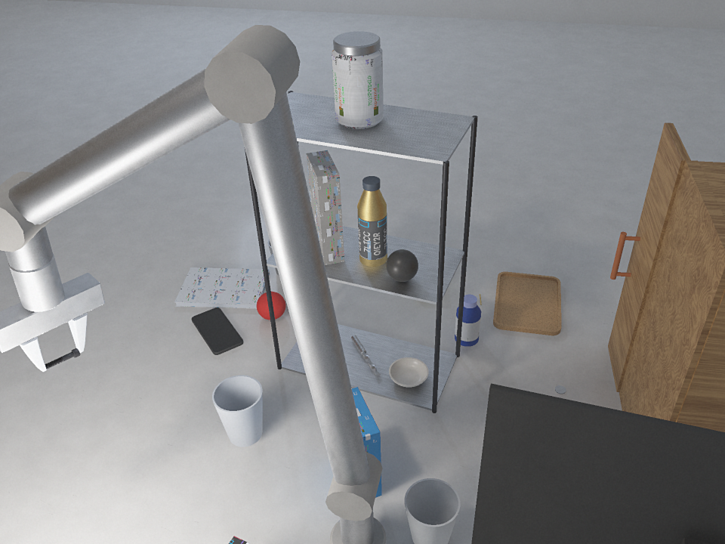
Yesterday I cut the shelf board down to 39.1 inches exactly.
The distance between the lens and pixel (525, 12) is 124.3 inches.
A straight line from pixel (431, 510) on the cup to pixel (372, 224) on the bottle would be 19.2 inches long.
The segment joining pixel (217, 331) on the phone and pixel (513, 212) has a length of 34.2 inches.
